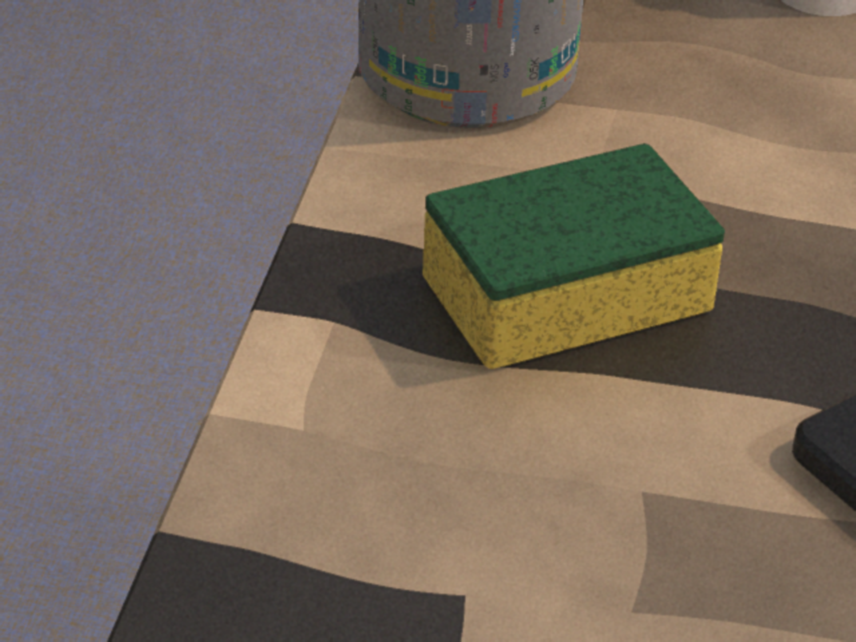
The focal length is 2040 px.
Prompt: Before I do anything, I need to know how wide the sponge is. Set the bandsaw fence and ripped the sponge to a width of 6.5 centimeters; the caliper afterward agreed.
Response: Using the given value, 6.5 centimeters.

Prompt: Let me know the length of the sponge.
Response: 9.9 centimeters.

